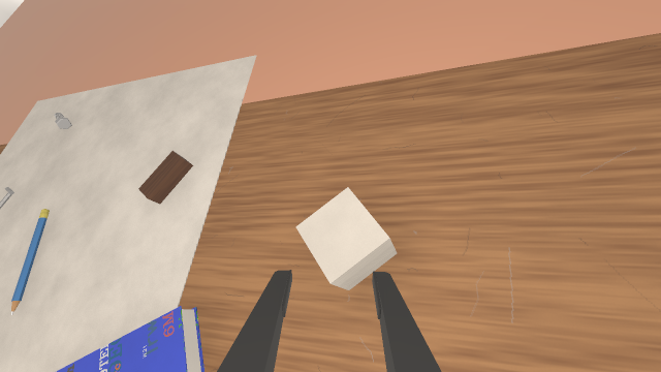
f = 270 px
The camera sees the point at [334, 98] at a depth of 28 centimeters.
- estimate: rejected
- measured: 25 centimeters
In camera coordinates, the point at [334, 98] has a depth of 25 centimeters.
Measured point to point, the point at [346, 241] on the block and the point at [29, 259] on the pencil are 34 centimeters apart.
